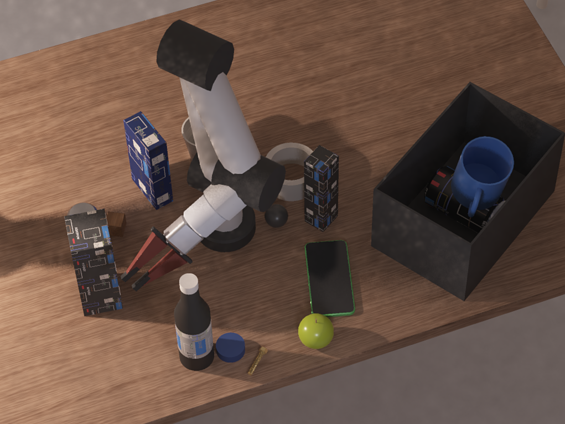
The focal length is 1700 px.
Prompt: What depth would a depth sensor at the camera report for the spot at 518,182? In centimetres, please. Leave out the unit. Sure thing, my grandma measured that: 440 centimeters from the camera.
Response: 440

